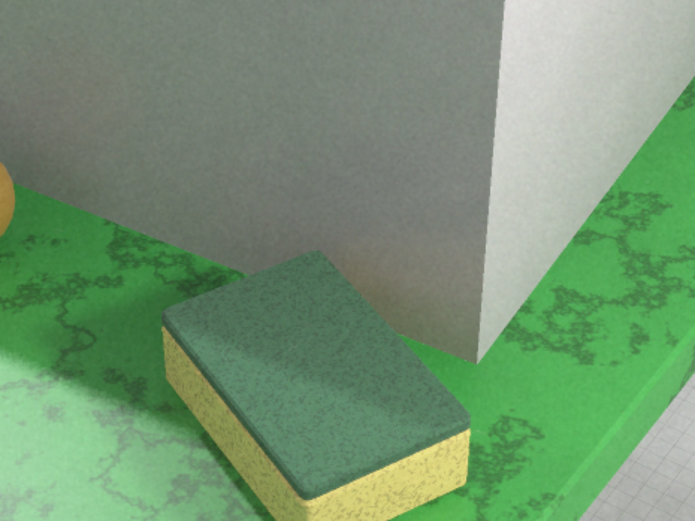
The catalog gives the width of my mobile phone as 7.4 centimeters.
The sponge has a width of 7.2 centimeters.
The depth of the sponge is 63.4 centimeters.
